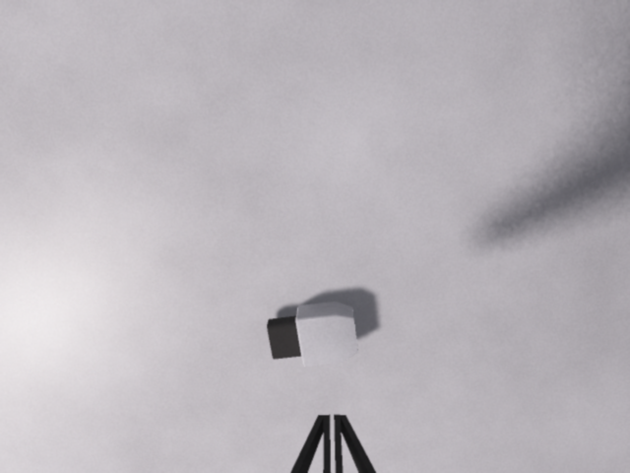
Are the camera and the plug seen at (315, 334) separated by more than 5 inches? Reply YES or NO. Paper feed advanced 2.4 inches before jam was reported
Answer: YES
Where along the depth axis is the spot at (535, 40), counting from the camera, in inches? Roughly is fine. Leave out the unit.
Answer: 6
